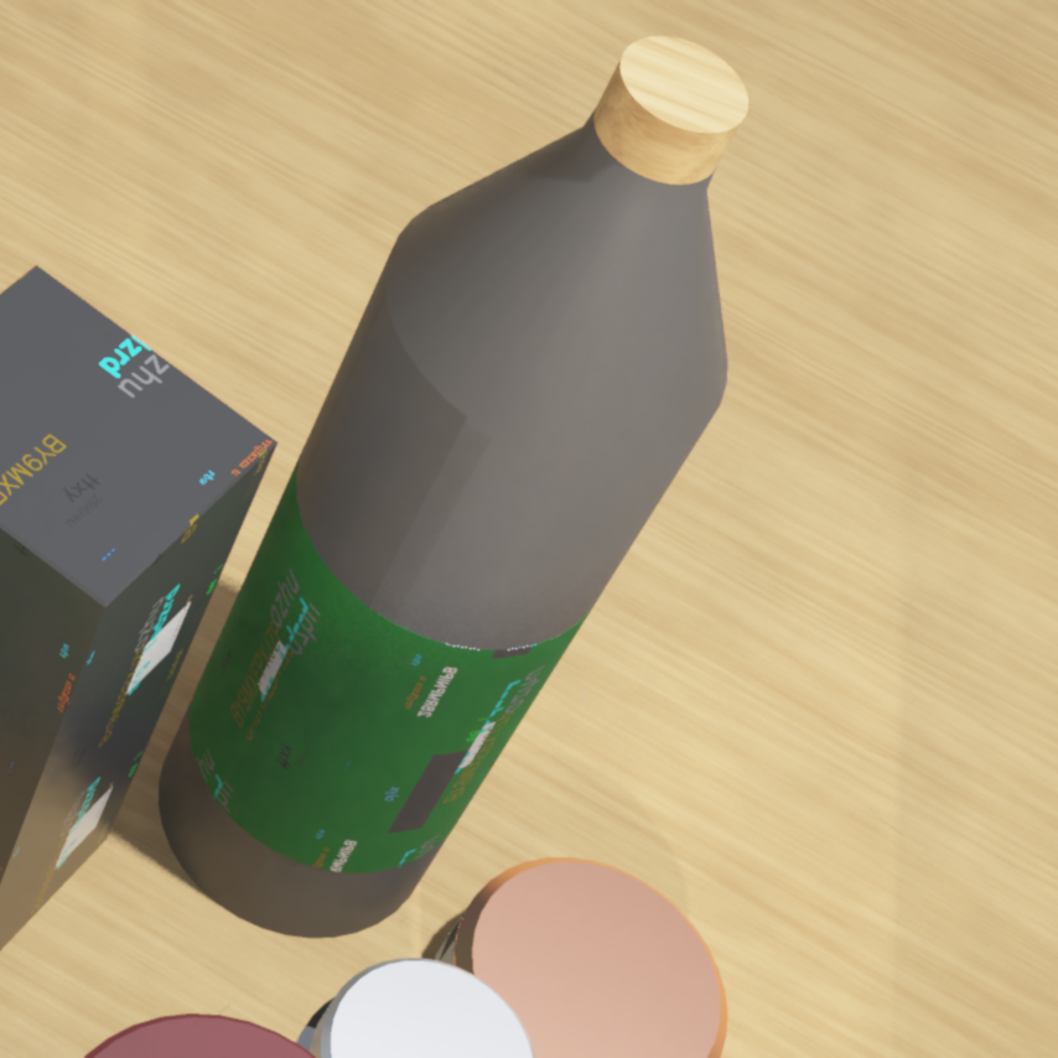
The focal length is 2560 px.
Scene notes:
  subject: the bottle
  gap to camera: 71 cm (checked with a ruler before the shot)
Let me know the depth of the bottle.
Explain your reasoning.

Depth ≈ 71.0 cm (given)
No estimate is needed, so the answer is 71.0 cm.
